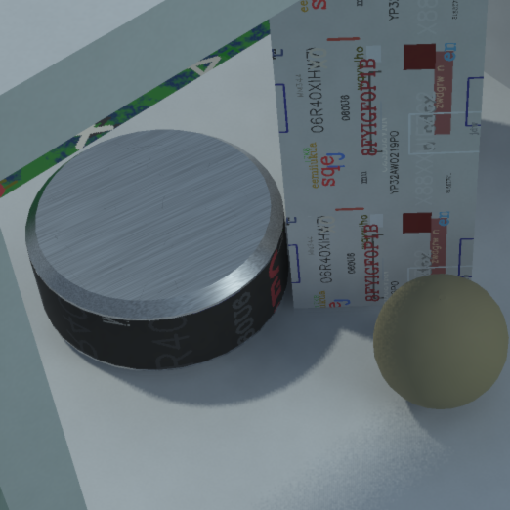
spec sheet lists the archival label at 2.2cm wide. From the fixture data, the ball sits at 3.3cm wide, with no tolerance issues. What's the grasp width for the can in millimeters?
65
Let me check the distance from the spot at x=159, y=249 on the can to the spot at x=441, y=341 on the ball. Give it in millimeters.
78
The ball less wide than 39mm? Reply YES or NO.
YES
